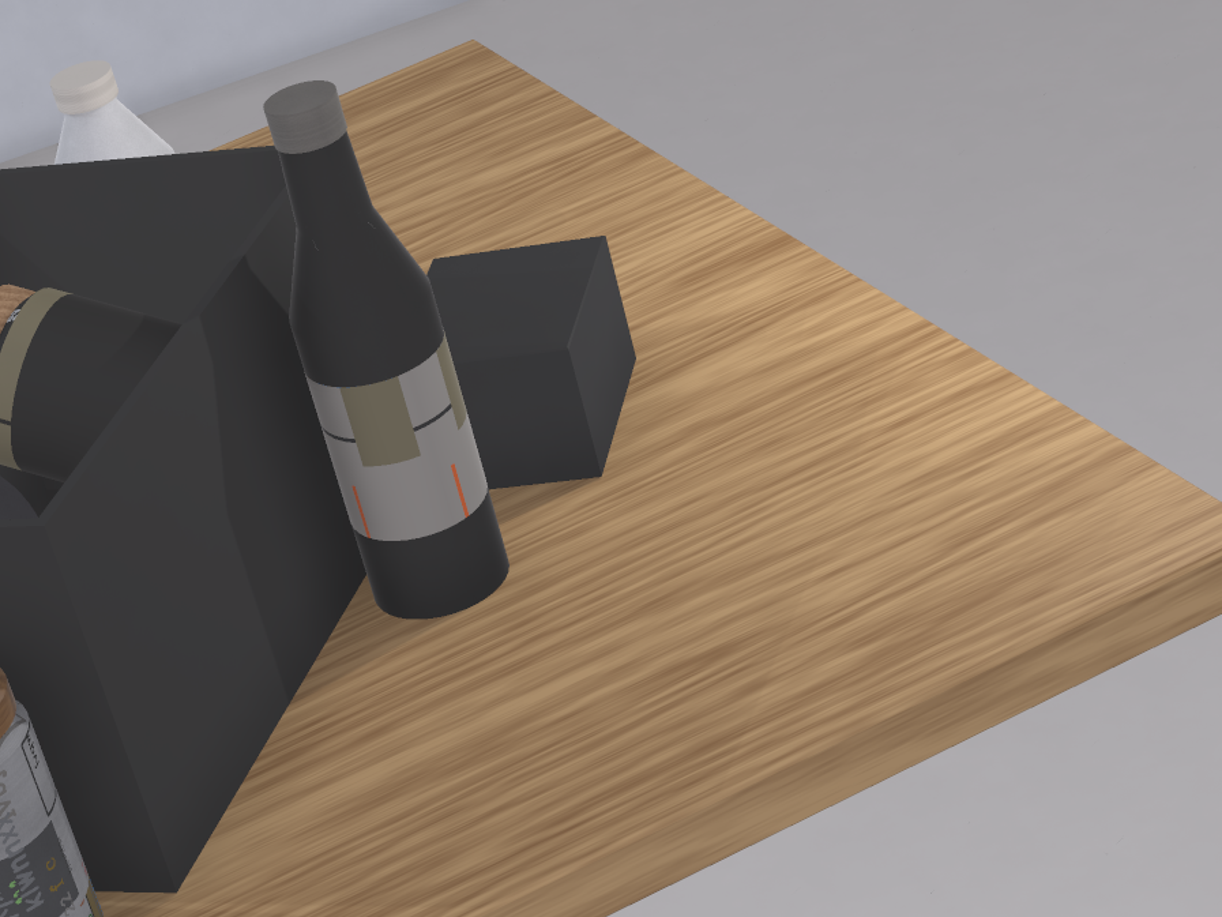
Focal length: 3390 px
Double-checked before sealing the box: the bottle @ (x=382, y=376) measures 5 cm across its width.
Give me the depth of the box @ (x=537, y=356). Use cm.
125 cm.
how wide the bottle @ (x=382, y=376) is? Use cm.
5 cm.
